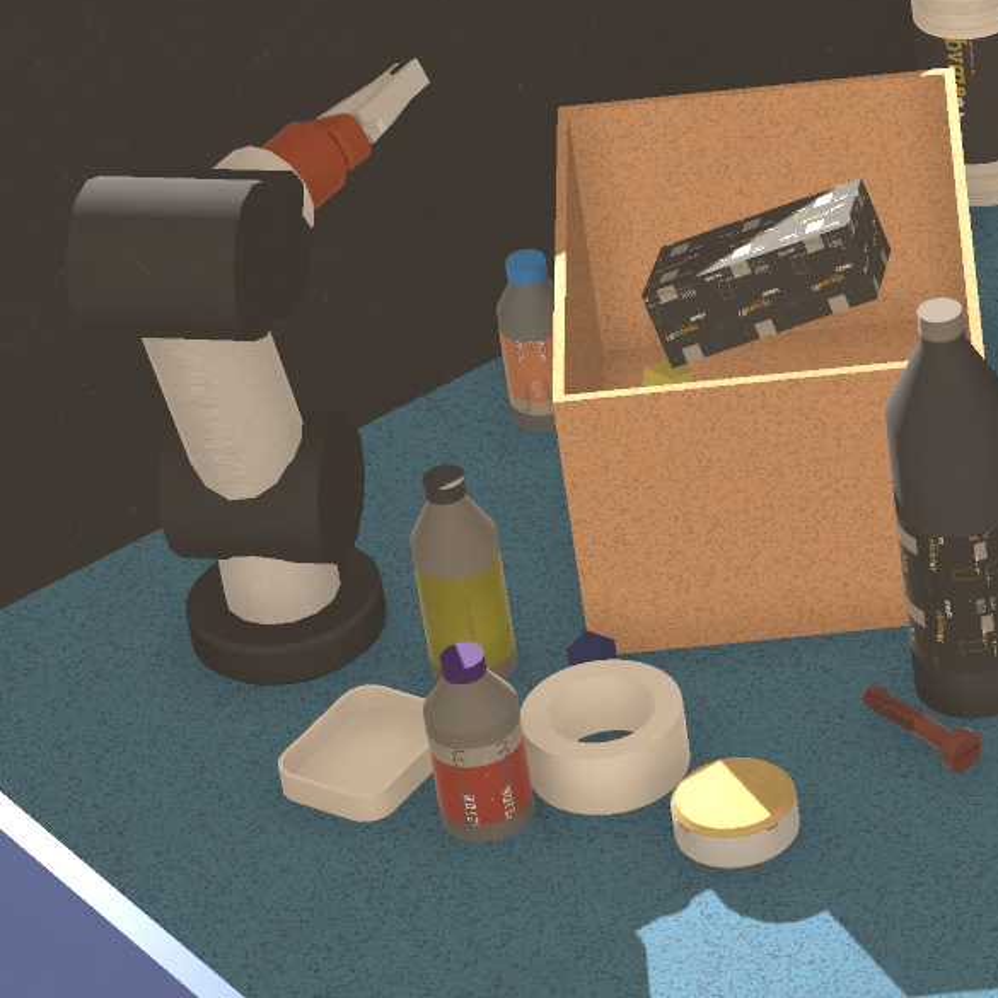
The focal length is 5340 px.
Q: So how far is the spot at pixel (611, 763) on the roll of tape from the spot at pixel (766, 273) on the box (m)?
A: I get 0.42 meters.
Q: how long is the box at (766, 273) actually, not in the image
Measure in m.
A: 0.18 meters.
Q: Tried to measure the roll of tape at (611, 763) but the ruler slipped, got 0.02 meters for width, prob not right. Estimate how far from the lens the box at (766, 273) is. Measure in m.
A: Roughly 3.85 meters from the viewpoint.
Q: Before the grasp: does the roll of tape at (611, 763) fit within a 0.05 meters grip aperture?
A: no
